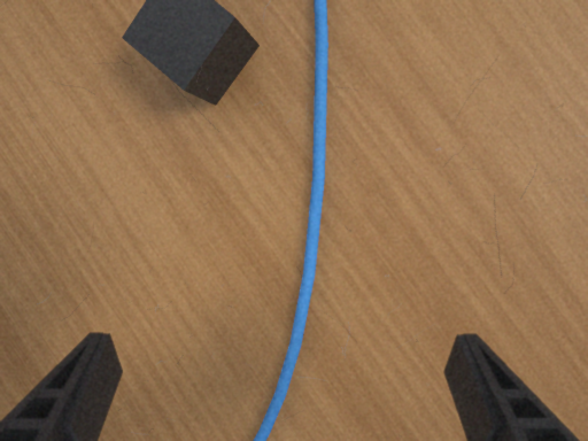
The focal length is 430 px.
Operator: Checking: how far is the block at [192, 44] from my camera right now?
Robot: 155 mm.
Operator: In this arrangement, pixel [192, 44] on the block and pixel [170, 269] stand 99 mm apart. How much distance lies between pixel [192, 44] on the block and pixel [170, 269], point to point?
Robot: 99 mm.
